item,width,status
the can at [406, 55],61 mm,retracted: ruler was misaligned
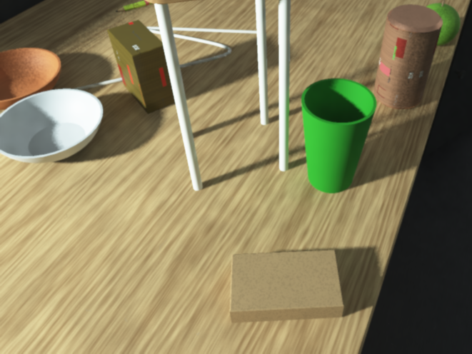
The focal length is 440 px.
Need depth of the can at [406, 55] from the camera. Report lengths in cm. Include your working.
True size: about 6.4 cm
Edge pixels: (380, 50), (431, 63)
Apparent size = sqrt((431 - 380)^2 + (63 - 50)^2) = 53 px
Depth = focal length * true size / apparent size = 440 * 6.4 / 53 = 53.1 cm
